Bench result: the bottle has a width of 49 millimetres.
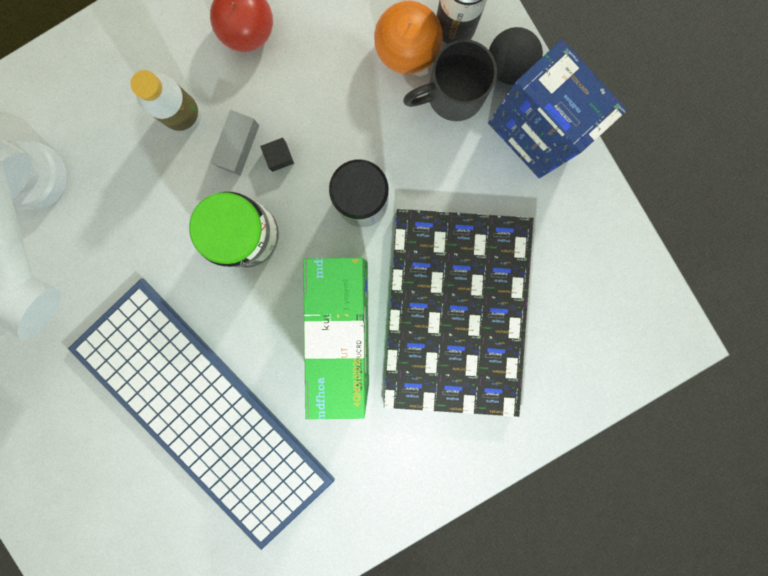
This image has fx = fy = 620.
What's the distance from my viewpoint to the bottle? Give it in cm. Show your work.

Physical size ≈ 4.9 cm, as given
Edge pixels: (153, 116), (177, 84)
Apparent size = √((177 − 153)² + (116 − 84)²) = 40 px
Depth = focal length × physical size ÷ apparent size = 620 × 4.9 ÷ 40 = 76.0 cm
